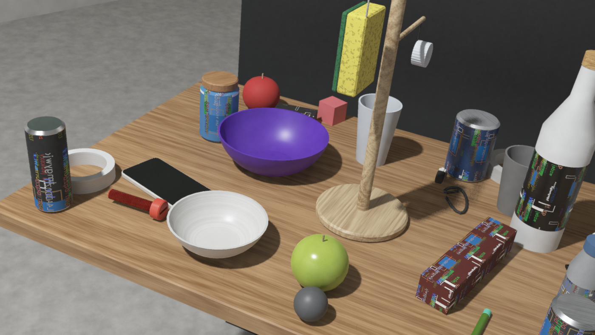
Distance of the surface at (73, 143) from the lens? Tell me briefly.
Somewhere near 284 cm.
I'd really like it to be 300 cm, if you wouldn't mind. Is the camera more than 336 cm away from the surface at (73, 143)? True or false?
False
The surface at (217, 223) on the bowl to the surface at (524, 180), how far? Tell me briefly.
About 46 cm apart.
